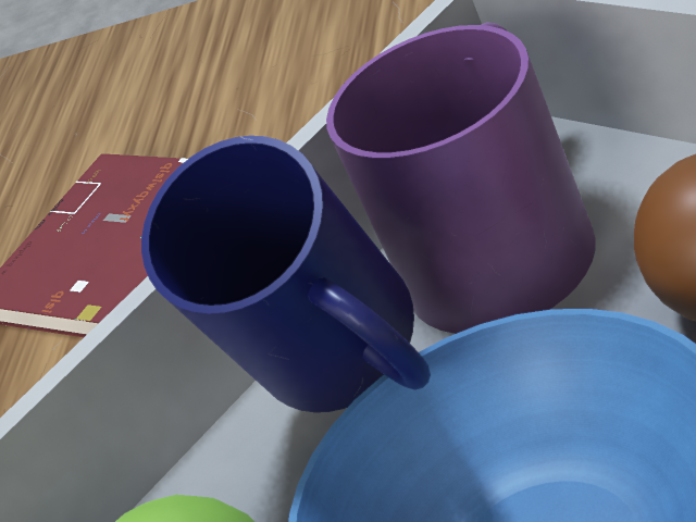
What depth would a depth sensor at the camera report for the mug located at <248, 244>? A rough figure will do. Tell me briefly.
The depth of the mug located at <248, 244> is 64 centimetres.

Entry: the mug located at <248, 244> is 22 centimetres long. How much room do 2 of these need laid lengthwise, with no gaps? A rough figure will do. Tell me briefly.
That comes to 44 centimetres.

